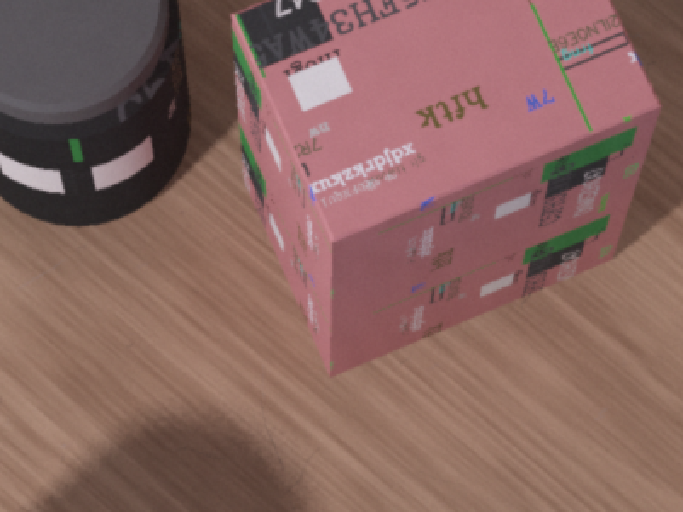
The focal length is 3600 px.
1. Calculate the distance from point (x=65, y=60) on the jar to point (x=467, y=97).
0.119m
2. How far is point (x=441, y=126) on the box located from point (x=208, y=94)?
0.187m
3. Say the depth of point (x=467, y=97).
0.928m
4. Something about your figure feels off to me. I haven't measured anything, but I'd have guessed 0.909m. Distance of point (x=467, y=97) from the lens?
0.928m
